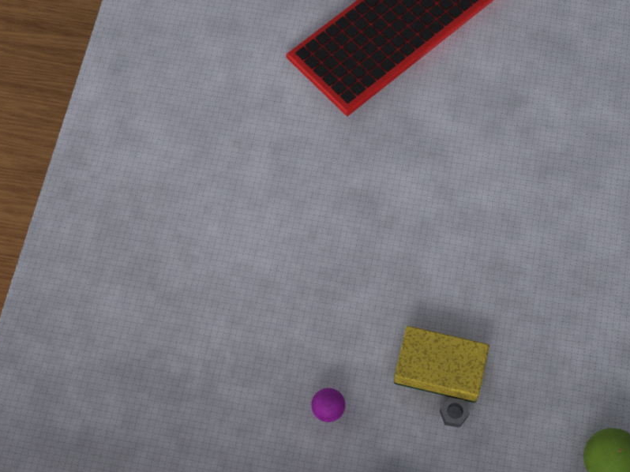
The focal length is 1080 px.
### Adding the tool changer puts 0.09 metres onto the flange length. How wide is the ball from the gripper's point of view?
0.04 metres

